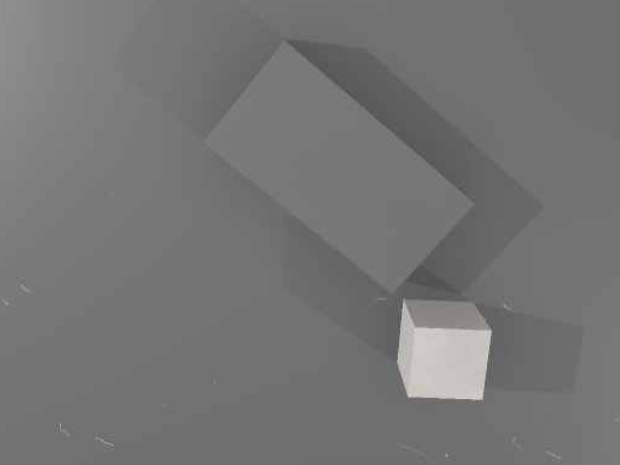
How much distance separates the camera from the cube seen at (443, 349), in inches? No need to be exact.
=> 14 inches.
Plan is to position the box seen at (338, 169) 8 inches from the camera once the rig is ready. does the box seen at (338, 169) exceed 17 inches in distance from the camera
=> No.
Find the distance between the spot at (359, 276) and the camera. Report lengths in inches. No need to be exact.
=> 15 inches.
